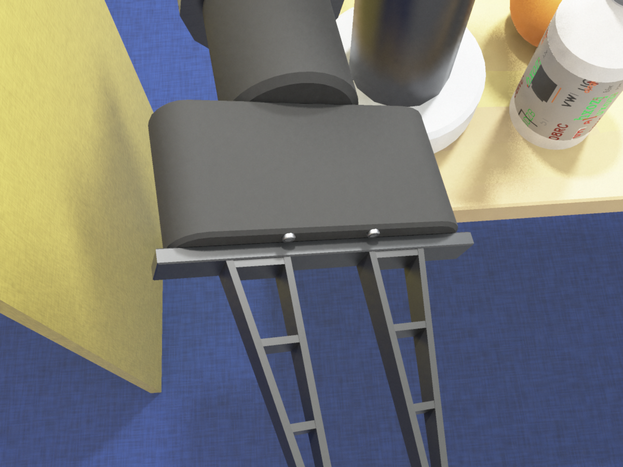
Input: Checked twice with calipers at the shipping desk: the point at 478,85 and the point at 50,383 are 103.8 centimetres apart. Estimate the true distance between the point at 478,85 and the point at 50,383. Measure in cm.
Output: 103.8
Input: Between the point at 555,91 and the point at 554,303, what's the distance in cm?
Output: 91.2
